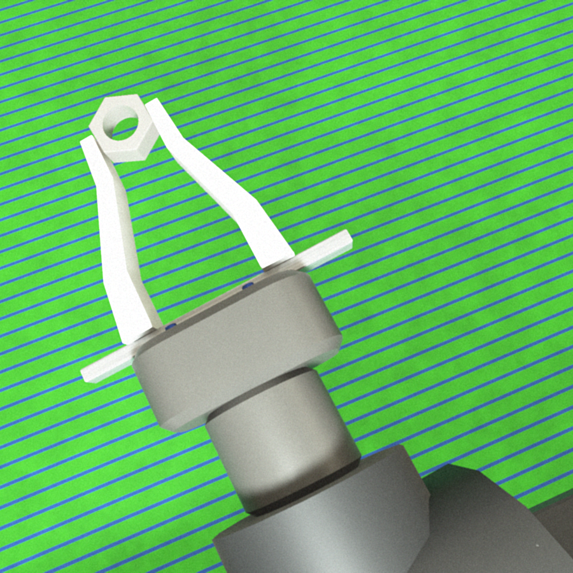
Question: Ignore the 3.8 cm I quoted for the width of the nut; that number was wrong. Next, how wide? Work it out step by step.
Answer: Depth ~ 31.4 cm
Endpoints: (99, 143), (149, 114)
Size in the image = sqrt((149 - 99)**2 + (143 - 114)**2) = 58 px
Focal length ~ 720 px
True size = depth * size in the image / focal length = 31.4 * 58 / 720 = 2.5 cm
